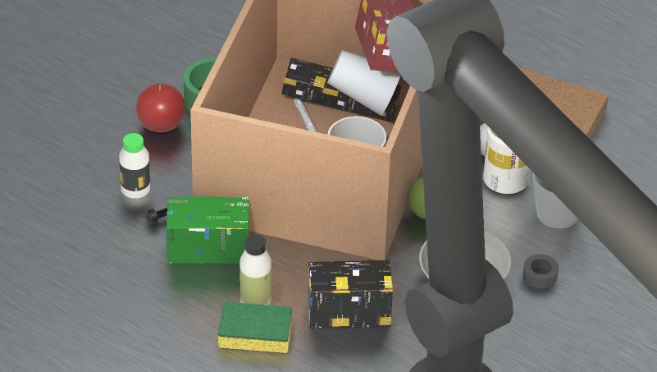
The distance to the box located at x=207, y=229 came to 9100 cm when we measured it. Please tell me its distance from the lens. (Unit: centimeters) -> It looks closer to 346 cm, so I'd double-check that 9100 cm.
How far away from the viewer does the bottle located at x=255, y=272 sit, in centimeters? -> Around 338 cm.
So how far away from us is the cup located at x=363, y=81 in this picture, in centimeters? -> Around 364 cm.
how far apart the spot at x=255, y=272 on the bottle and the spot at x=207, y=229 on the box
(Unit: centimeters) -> Around 12 cm.
